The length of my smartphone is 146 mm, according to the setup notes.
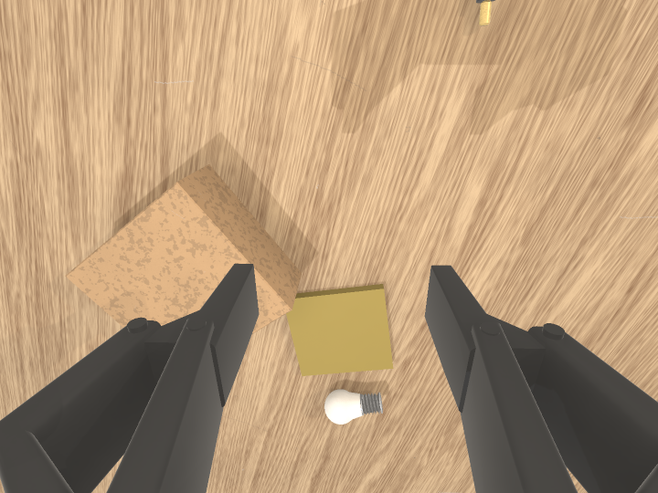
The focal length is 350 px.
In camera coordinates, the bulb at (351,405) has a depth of 289 mm.
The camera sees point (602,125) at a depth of 211 mm.
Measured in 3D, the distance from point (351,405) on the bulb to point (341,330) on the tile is 66 mm.
